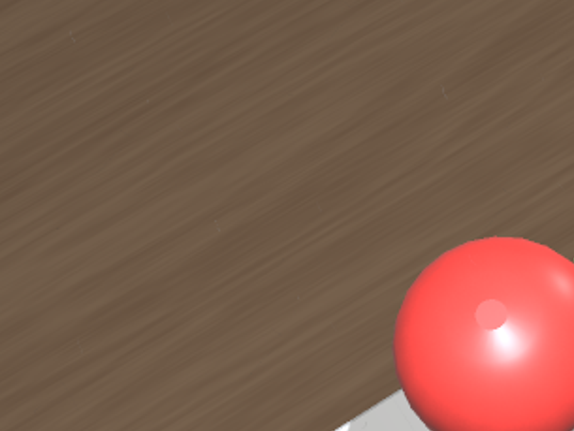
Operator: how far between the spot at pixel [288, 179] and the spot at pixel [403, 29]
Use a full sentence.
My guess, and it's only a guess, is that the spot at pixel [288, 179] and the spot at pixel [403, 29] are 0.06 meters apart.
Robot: Measured in 3D, the distance from the spot at pixel [288, 179] to the spot at pixel [403, 29] is 0.183 meters.
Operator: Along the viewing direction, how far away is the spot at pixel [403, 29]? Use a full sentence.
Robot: The spot at pixel [403, 29] sits 2.162 meters from the camera.
